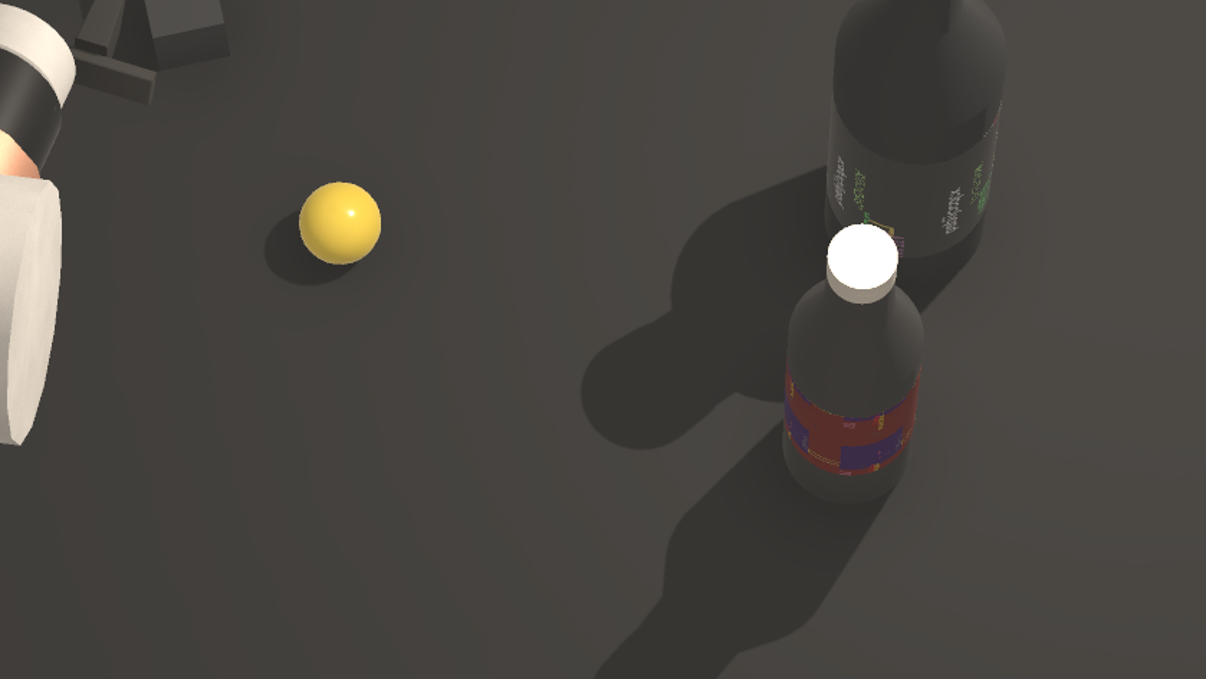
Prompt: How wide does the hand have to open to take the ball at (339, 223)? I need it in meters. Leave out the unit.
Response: 0.04

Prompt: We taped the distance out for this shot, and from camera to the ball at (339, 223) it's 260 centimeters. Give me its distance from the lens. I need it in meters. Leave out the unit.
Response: 2.6

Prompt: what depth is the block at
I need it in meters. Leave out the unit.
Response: 2.65

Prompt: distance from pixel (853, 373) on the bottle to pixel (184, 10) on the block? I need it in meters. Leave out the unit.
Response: 0.41

